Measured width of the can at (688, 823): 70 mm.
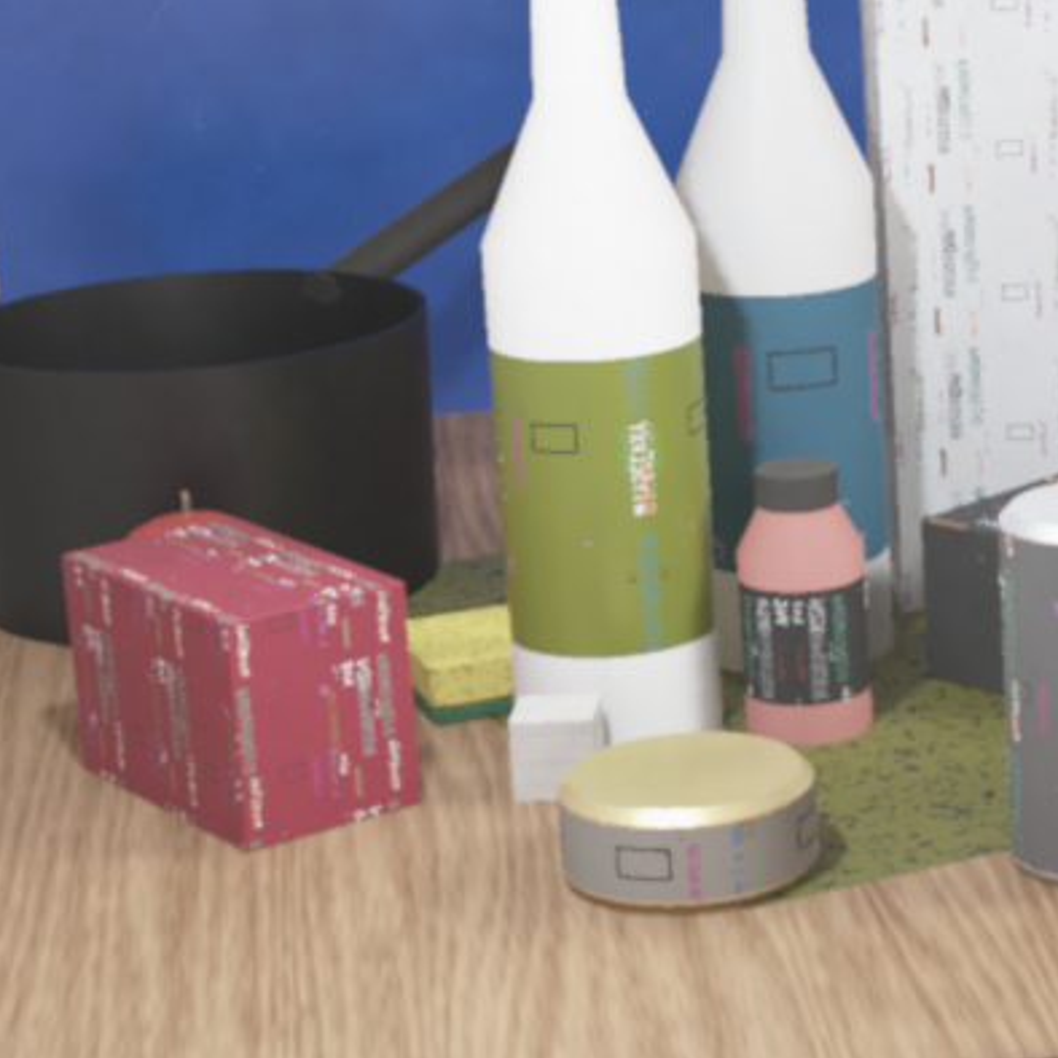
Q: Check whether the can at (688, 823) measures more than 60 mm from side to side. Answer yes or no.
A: Yes.
